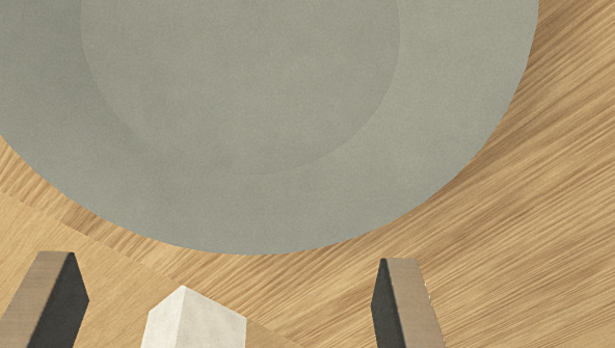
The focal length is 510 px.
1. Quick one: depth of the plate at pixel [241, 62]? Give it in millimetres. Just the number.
216
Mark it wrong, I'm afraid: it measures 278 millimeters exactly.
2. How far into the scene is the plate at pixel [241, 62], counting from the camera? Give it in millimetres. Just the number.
278
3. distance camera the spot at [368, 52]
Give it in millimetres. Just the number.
278
